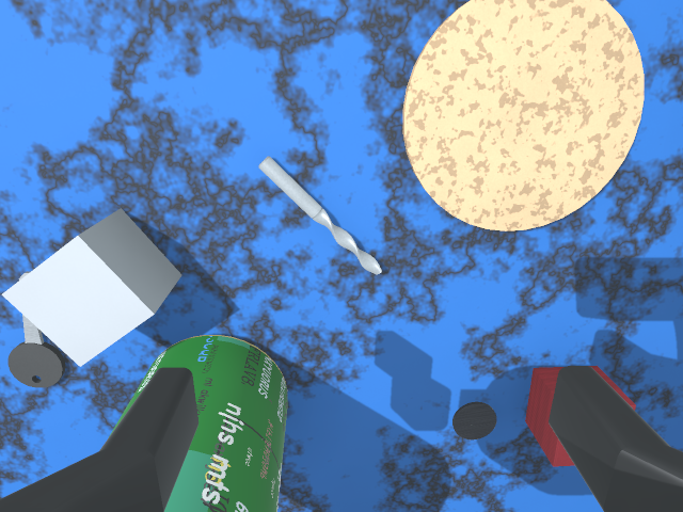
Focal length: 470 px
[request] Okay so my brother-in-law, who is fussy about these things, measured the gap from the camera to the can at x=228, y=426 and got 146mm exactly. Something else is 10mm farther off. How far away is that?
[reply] 156mm.
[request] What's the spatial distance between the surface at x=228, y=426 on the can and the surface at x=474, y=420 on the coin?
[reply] Around 119mm.
